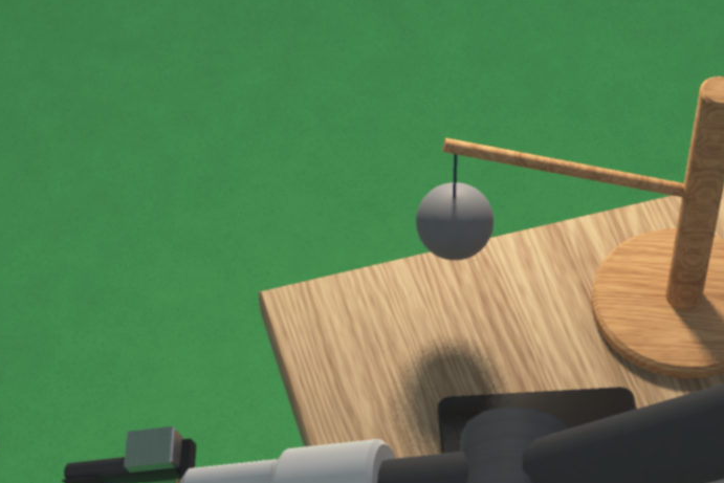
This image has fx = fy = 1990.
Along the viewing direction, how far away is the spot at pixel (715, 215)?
Roughly 1.411 metres.
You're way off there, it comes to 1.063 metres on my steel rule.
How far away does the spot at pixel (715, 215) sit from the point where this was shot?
1.063 metres.
